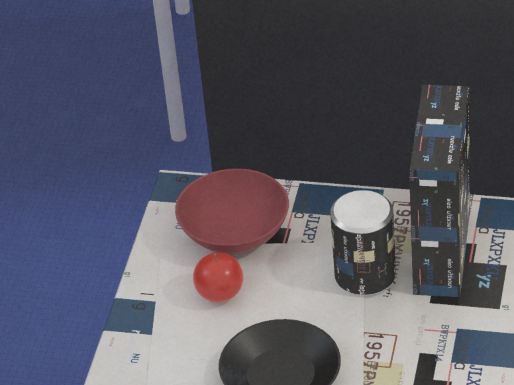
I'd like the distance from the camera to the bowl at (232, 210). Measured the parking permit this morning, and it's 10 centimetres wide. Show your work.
Physical span ≈ 13.8 cm
Endpoints: (175, 211), (287, 211)
Apparent span = 287 − 175 = 112 px
Focal length ≈ 2090 px
Distance from the camera = focal length × physical span / apparent span = 2090 × 13.8 / 112 = 257.5 cm
